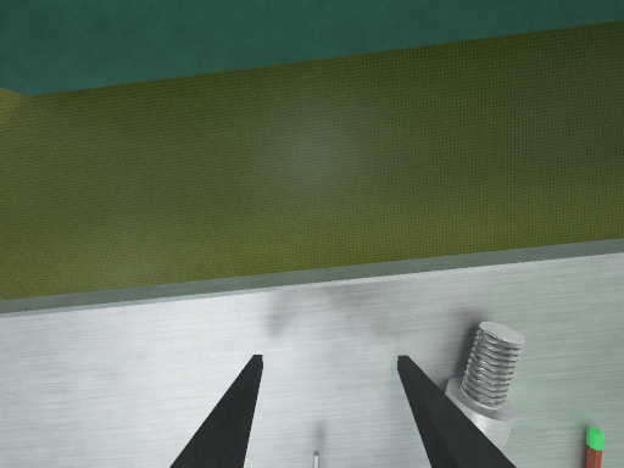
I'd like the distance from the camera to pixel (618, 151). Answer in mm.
846 millimetres

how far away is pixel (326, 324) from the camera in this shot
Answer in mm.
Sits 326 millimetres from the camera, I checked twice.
326 millimetres

